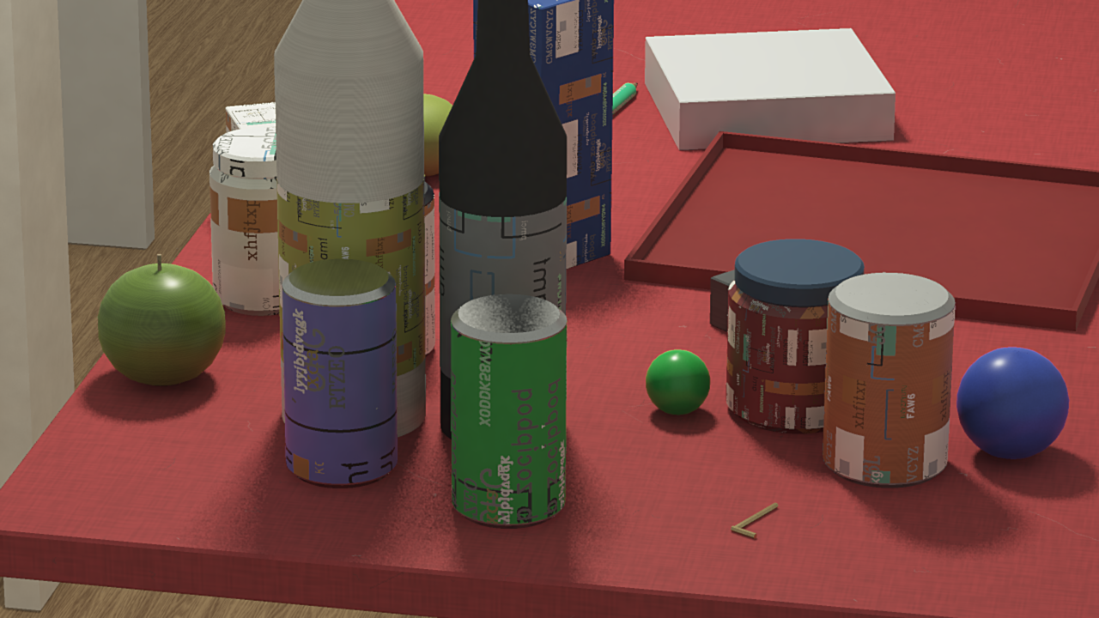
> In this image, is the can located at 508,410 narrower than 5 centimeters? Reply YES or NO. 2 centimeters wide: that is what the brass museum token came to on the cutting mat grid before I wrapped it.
NO.
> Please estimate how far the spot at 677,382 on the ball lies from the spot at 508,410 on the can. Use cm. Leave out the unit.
19
